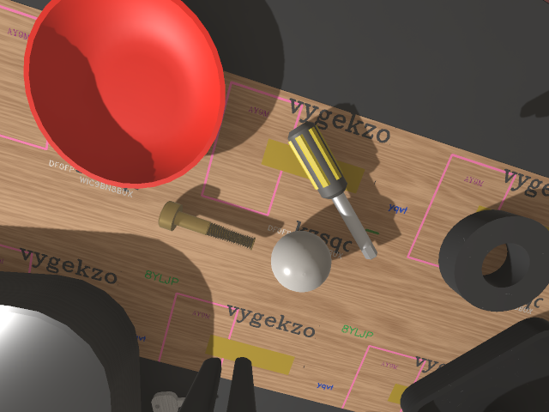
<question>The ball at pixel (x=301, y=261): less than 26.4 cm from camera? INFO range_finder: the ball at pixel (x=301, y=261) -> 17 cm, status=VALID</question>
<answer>yes</answer>
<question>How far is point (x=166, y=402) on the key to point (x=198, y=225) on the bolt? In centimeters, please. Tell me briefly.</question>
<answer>I get 15.6 cm.</answer>
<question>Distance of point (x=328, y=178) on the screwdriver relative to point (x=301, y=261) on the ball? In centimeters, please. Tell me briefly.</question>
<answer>I get 5.3 cm.</answer>
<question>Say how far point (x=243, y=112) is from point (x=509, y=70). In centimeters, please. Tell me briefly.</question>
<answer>Straight line: 17.3 cm.</answer>
